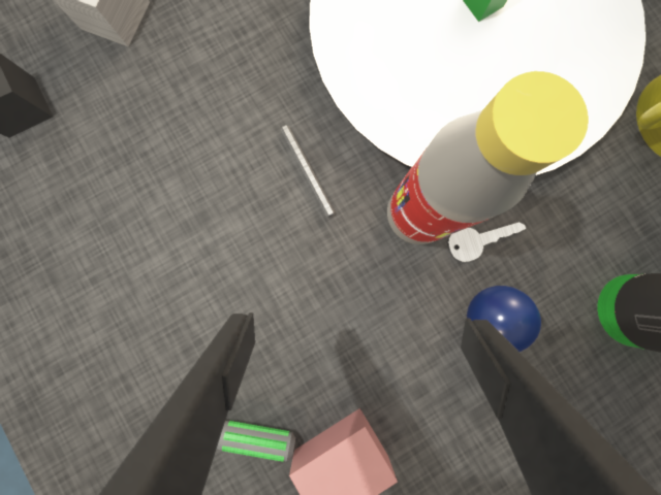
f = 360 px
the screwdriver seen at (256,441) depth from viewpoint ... 8.8 inches
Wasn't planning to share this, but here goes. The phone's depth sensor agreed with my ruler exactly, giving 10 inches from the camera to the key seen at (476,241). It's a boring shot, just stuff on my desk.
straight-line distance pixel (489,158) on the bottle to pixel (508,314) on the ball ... 4.9 inches
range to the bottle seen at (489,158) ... 4.8 inches
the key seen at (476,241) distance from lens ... 10 inches
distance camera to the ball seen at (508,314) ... 8.3 inches
